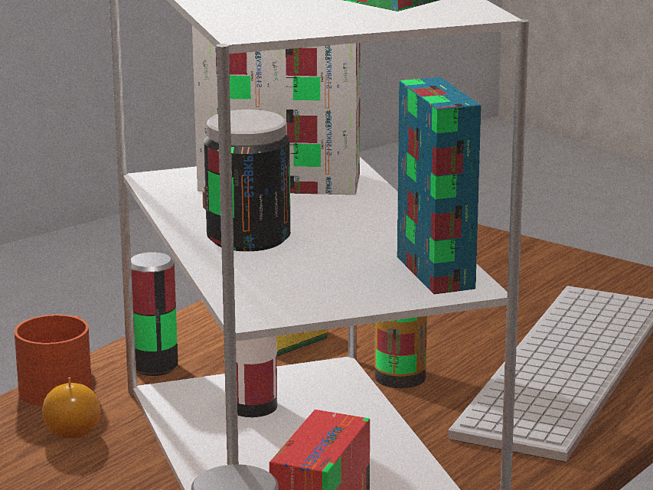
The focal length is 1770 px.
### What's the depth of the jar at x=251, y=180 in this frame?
approx. 1.6 meters

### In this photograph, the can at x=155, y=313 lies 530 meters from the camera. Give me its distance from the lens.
530 meters can't be right. It looks like about 2 meters.

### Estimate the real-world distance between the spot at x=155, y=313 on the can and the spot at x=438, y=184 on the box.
approx. 0.6 meters

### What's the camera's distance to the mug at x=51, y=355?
approx. 1.9 meters

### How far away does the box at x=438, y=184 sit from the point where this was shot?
approx. 1.5 meters

